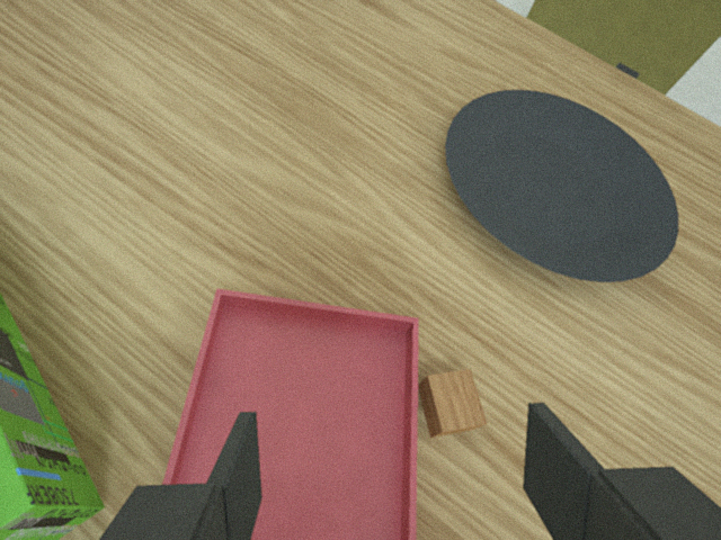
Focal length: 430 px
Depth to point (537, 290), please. Roughly 377 mm
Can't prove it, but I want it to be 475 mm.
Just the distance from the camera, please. Roughly 377 mm
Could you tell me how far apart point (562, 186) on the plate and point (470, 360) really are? Roughly 225 mm
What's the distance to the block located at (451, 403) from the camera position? Roughly 288 mm
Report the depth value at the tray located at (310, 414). Roughly 291 mm
